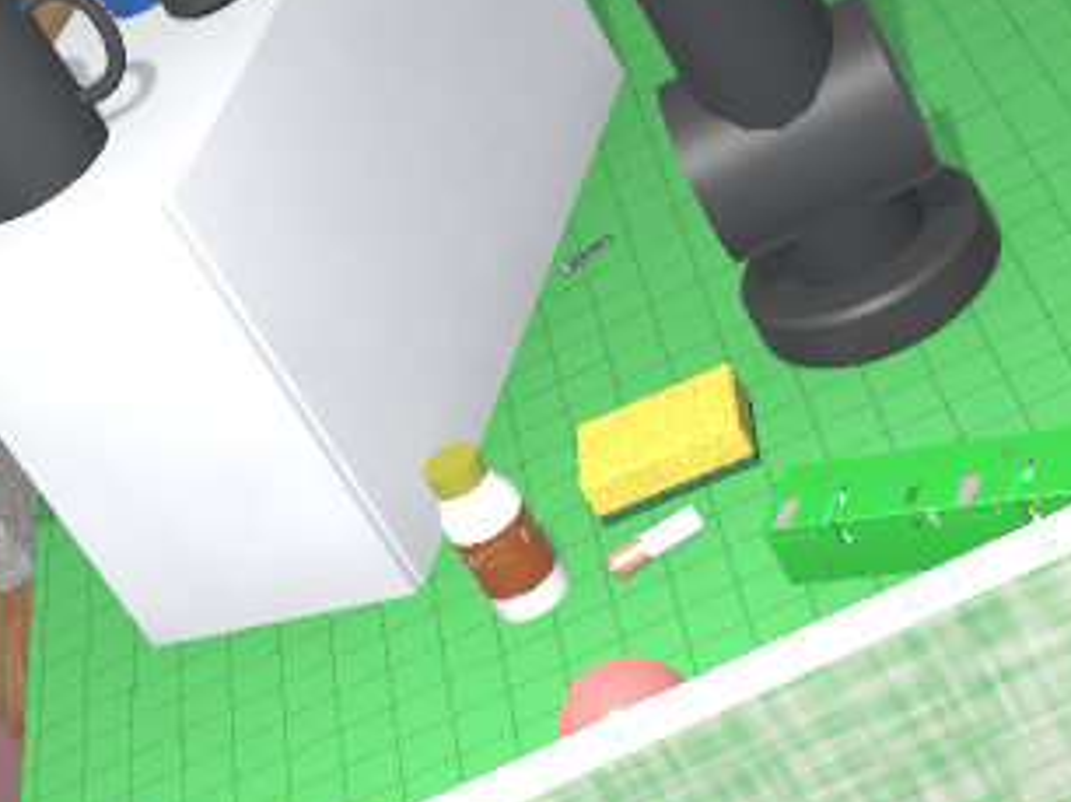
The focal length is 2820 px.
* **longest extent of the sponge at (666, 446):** 0.09 meters
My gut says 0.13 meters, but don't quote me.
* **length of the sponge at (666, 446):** 0.09 meters
